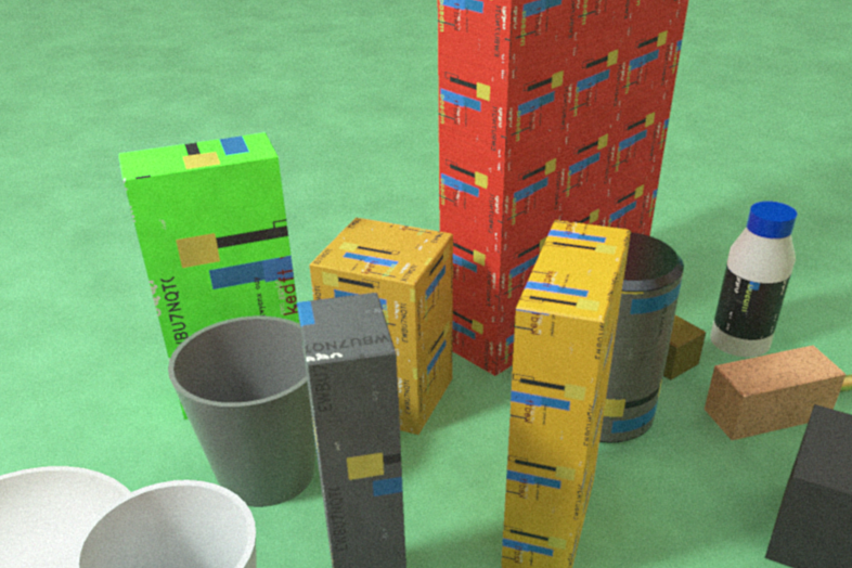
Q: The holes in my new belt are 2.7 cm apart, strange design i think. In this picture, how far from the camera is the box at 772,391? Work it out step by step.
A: Real size ≈ 4.9 cm
Opposite edges: (767, 354), (783, 429)
Apparent size = √((783 - 767)² + (429 - 354)²) = 77 px
Focal length ≈ 850 px
Depth = focal length × real size / apparent size = 850 × 4.9 / 77 = 54.1 cm
